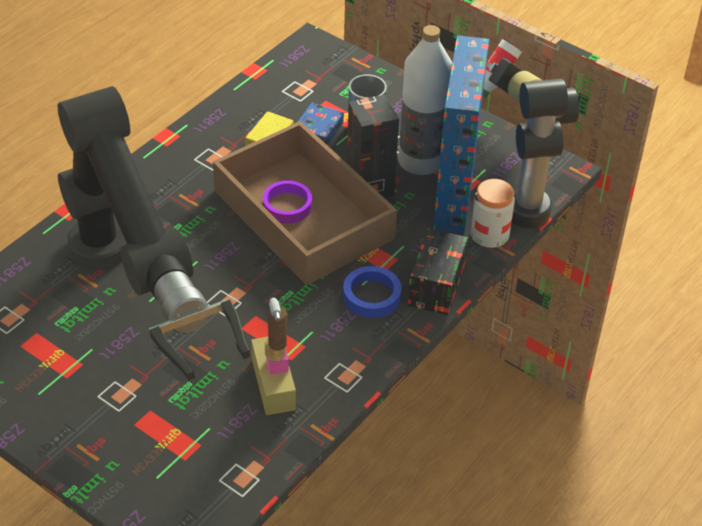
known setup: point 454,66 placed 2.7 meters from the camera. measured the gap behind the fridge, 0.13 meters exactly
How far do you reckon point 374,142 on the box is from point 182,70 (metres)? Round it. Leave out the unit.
2

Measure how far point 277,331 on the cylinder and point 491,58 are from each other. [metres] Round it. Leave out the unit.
0.9

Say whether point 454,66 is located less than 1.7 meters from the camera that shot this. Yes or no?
No.

